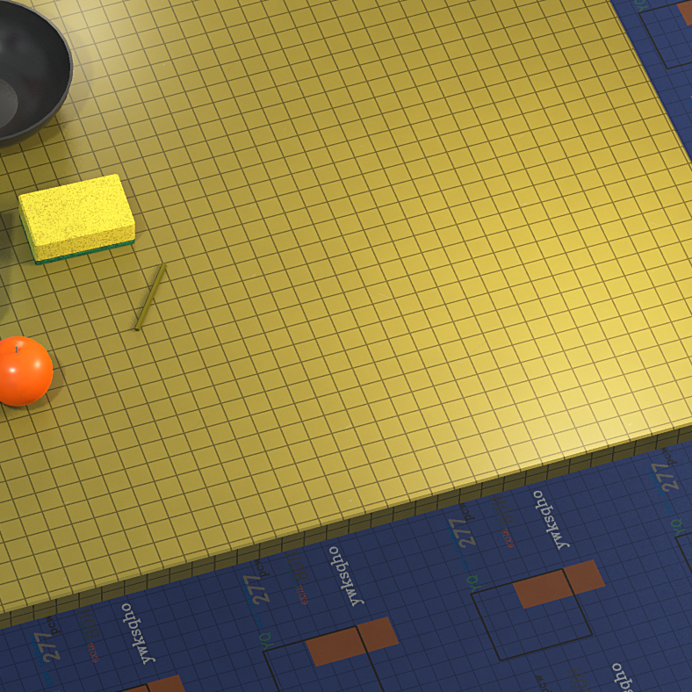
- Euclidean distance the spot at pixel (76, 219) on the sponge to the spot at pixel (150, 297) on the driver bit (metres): 0.11
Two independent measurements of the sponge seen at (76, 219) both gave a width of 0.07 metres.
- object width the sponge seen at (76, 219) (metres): 0.07
